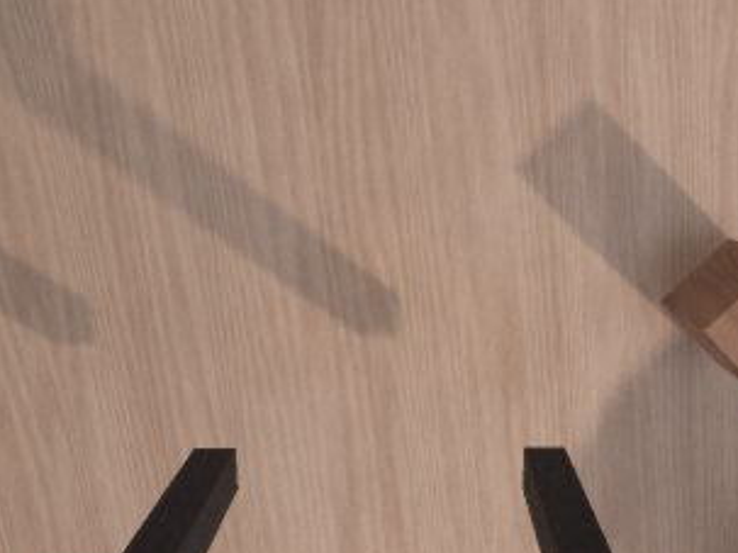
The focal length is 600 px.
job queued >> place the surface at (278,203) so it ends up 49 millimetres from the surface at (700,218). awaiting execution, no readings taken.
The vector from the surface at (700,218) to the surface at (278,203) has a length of 122 millimetres.
